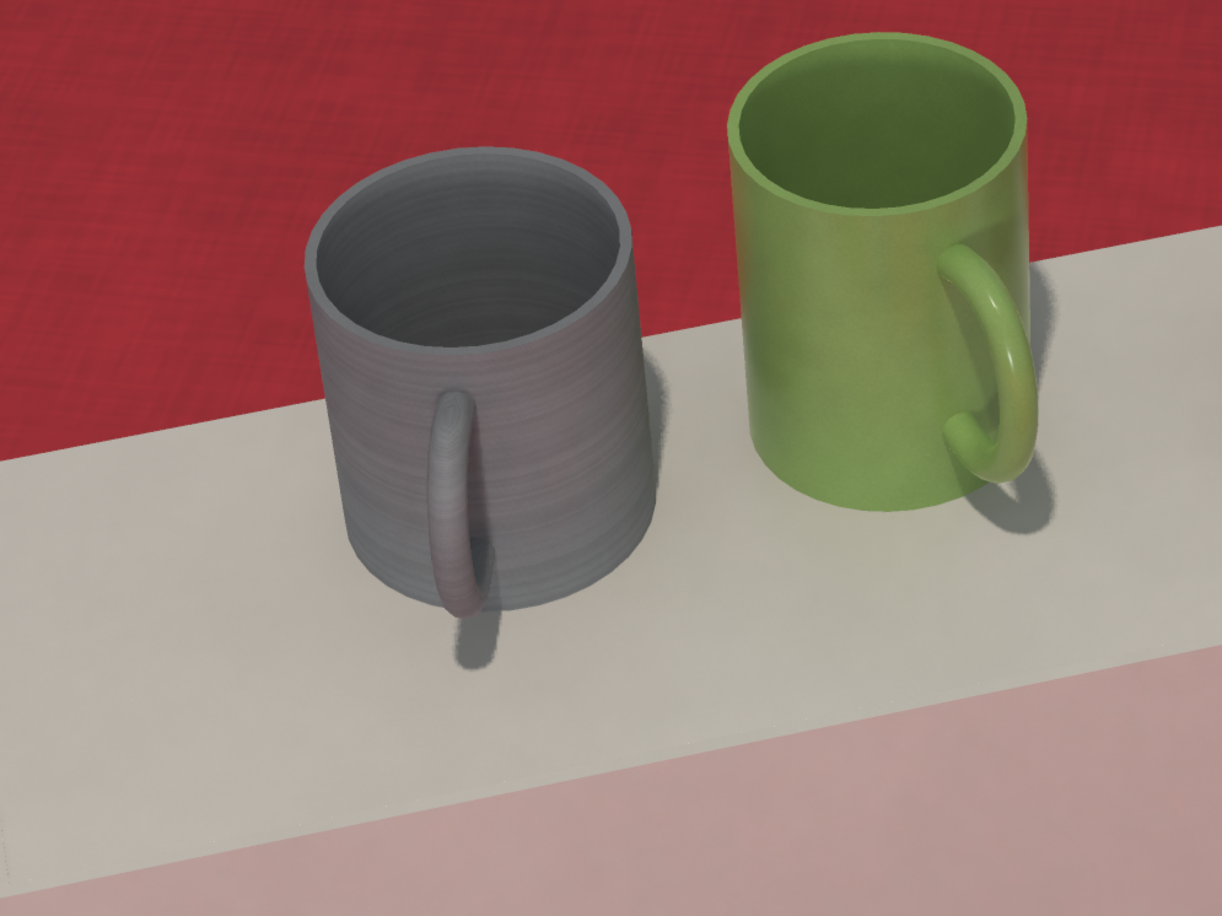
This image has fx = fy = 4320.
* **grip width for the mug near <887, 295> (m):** 0.076
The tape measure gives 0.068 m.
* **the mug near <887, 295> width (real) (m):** 0.068
